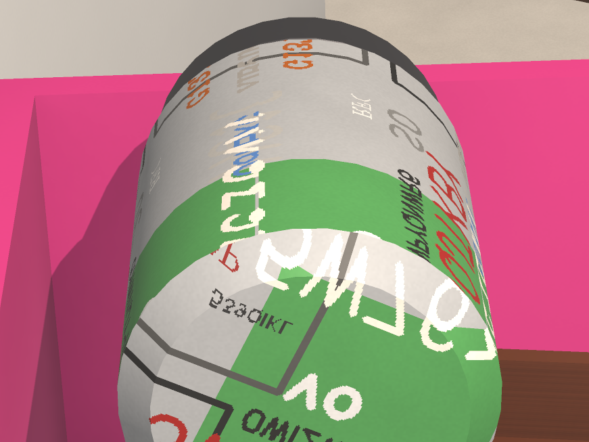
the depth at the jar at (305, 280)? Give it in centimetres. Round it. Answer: ~40 cm.
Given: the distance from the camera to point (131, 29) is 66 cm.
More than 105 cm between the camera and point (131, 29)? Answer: No.
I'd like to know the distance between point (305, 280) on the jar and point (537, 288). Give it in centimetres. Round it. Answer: ~16 cm.
